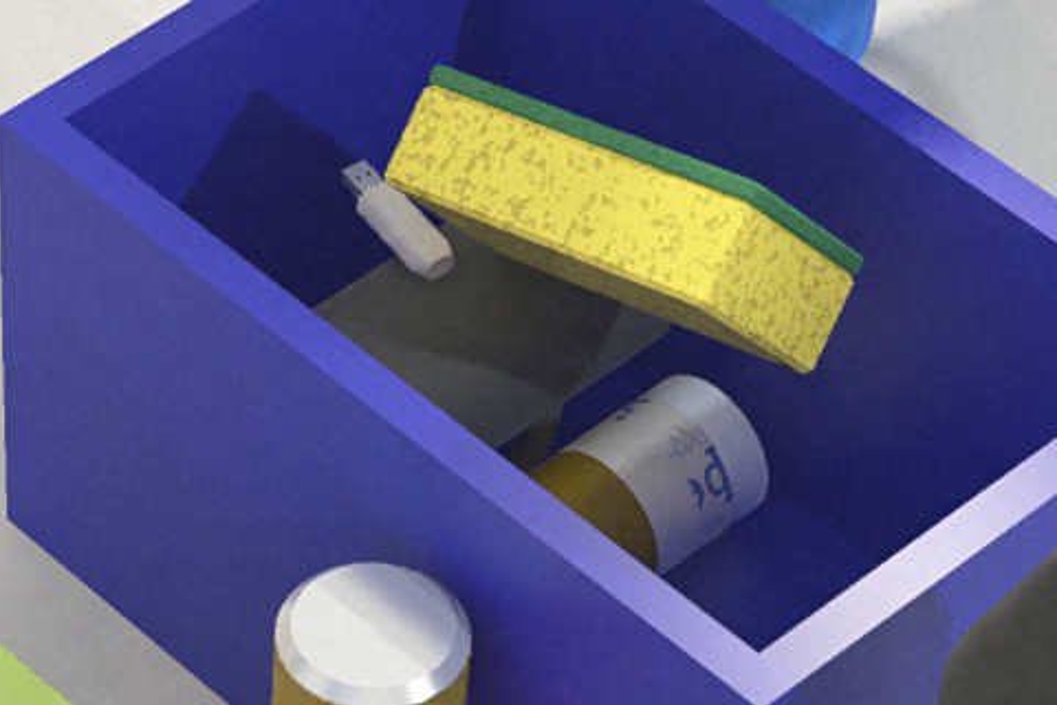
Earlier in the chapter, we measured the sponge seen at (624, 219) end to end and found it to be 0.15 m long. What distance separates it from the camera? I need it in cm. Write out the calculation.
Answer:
Actual span = 15.0 cm (as stated)
Edge pixels: (405, 129), (843, 303)
Span in the image = √((843 - 405)² + (303 - 129)²) = 471 px
Focal length ≈ 4810 px
Depth = focal length × actual span / span in the image = 4810 × 15.0 / 471 = 153.2 cm
